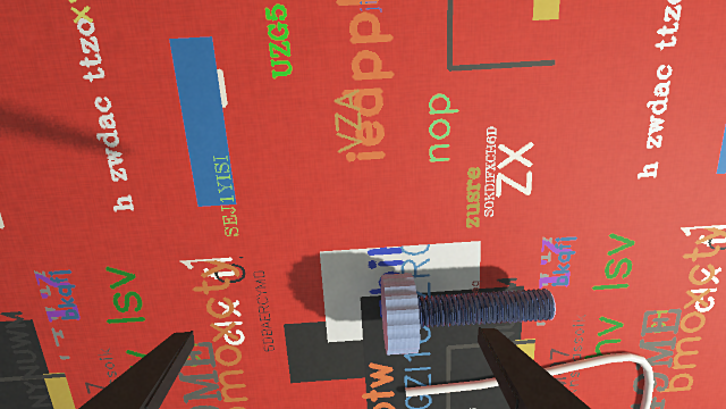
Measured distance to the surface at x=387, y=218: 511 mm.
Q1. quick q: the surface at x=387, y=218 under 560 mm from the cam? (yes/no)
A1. yes

